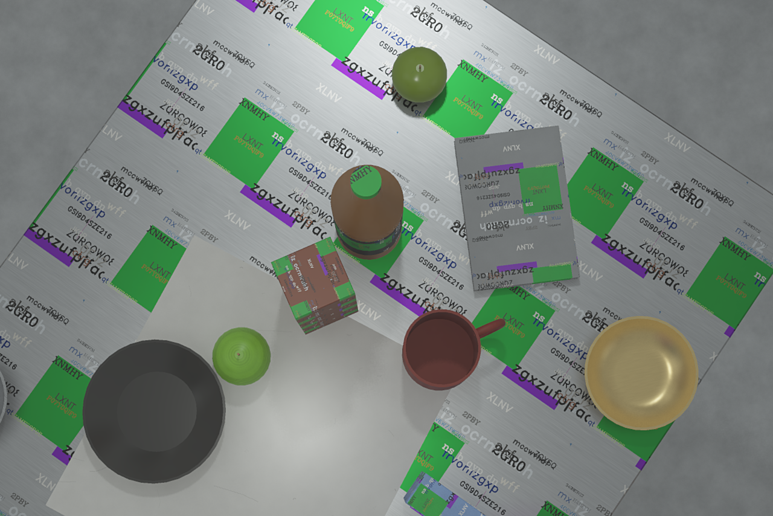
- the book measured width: 0.12 metres.
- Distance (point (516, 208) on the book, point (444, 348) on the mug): 0.18 metres.
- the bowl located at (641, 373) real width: 0.13 metres.
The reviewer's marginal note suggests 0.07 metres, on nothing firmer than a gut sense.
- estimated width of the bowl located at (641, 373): 0.13 metres.
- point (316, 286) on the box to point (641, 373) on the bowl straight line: 0.42 metres.
